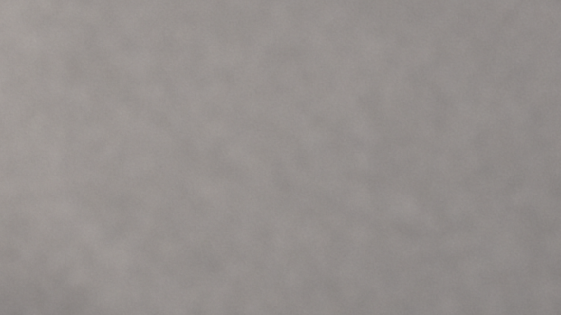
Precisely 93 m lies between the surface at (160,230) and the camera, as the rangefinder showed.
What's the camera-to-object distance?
About 1.46 m, going by the photo. Is 93 m a typo?

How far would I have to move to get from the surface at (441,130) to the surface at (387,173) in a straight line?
0.04 m

